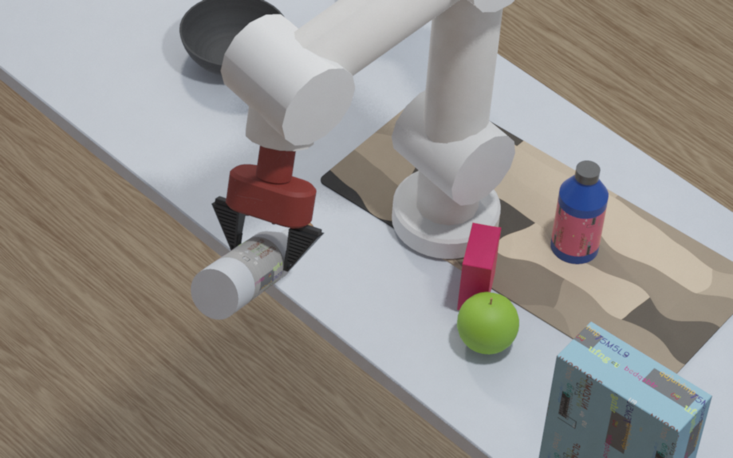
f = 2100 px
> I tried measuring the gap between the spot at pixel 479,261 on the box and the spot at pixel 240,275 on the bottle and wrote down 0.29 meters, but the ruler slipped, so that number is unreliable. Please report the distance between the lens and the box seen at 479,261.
About 2.5 meters.
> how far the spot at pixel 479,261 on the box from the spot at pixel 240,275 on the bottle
About 0.32 meters.
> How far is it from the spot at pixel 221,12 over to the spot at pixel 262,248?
About 0.58 meters.
